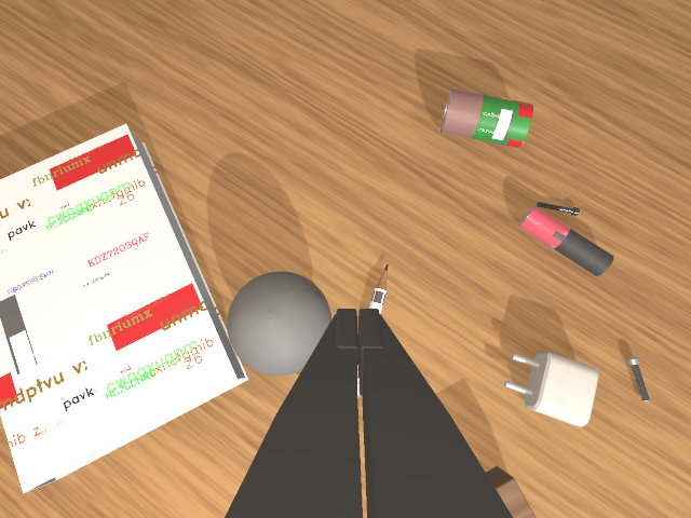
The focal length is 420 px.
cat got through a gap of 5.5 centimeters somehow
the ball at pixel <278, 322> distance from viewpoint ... 23.9 centimeters
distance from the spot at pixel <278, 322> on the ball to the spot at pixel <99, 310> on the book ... 13.3 centimeters
